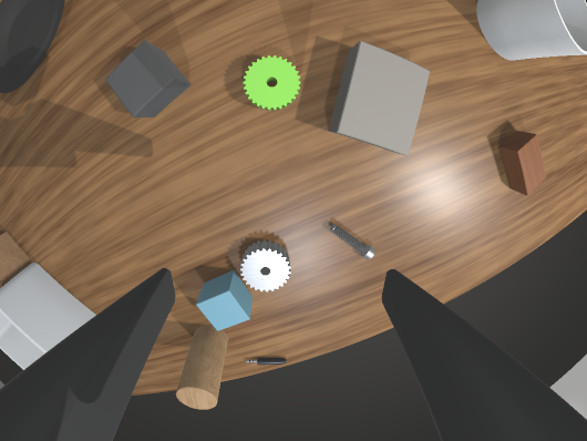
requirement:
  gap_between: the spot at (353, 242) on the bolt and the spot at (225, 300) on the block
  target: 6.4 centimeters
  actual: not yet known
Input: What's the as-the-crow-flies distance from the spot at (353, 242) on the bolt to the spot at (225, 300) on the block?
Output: 12.6 centimeters
